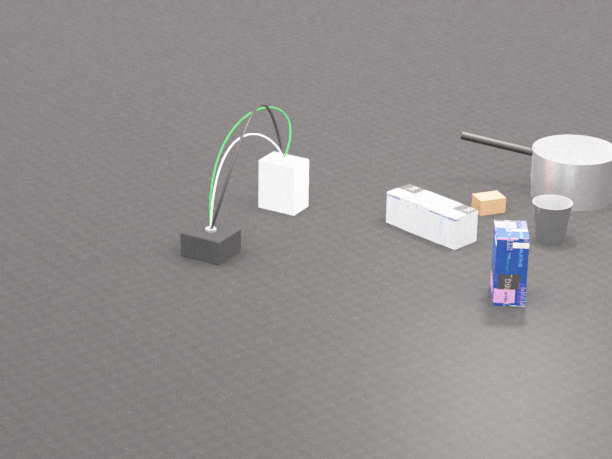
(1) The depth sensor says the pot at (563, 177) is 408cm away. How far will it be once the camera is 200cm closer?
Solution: 208cm.
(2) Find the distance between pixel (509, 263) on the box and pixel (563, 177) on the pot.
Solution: Roughly 54cm.
